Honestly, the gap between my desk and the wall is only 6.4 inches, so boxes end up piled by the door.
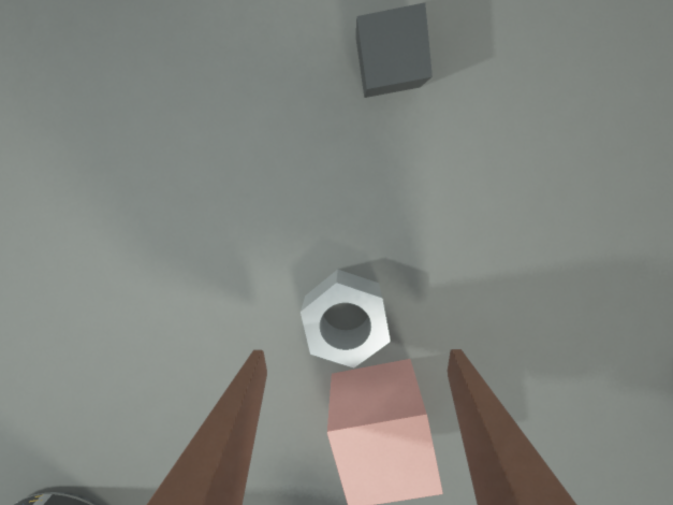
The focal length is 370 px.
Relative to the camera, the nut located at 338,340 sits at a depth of 6.1 inches.
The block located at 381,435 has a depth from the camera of 5.3 inches.
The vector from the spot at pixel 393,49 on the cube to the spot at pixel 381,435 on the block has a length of 5.1 inches.
